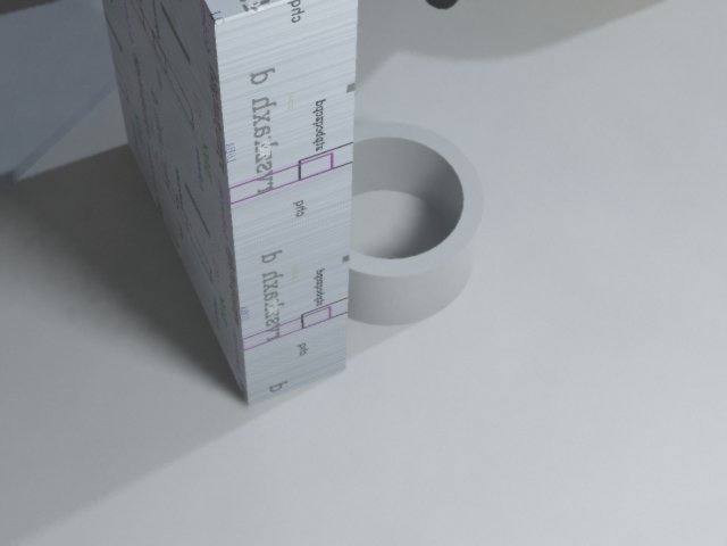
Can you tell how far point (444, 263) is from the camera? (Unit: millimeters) 715 mm.
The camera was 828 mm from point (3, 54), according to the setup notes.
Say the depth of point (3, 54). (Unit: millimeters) 828 mm.
